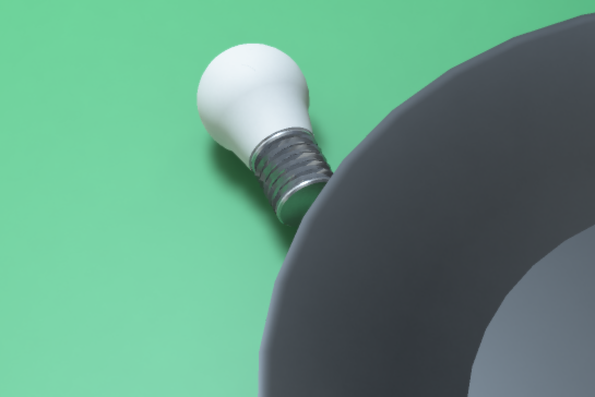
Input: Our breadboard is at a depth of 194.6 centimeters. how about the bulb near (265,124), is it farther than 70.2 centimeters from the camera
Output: No
